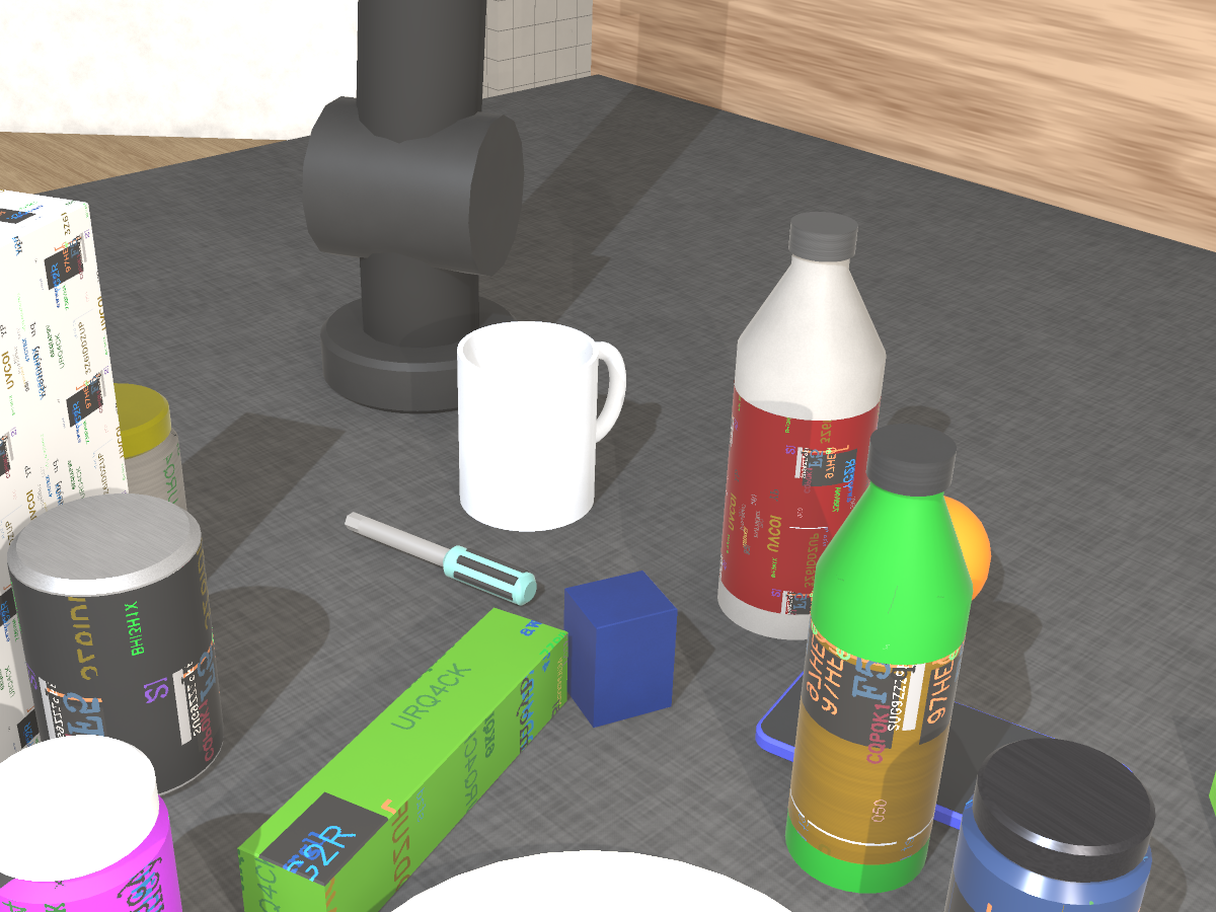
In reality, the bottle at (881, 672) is 5.5 cm wide.
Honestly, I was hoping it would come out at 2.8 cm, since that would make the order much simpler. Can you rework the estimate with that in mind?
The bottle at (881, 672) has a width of 5.5 cm.
